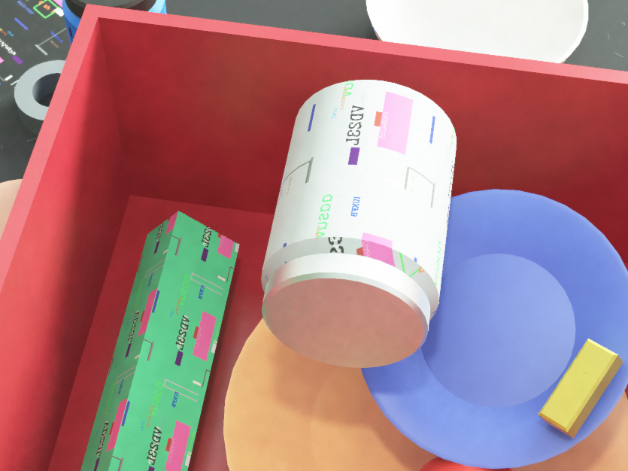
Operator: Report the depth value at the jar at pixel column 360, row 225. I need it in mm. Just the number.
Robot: 564
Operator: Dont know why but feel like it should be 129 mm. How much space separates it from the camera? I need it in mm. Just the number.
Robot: 564
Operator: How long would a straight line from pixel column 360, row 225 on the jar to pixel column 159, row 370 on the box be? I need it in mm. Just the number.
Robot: 181
